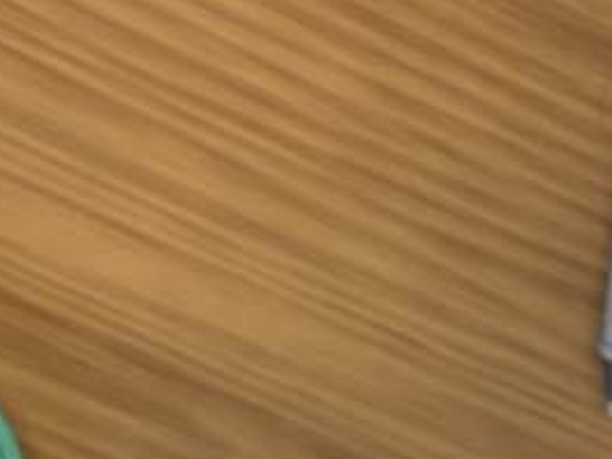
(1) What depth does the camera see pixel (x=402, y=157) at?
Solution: 25.8 centimeters, roughly.
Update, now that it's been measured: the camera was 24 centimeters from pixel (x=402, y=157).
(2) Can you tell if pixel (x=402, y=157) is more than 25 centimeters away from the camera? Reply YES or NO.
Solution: NO
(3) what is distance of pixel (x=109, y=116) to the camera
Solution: 24.9 centimeters from the camera.
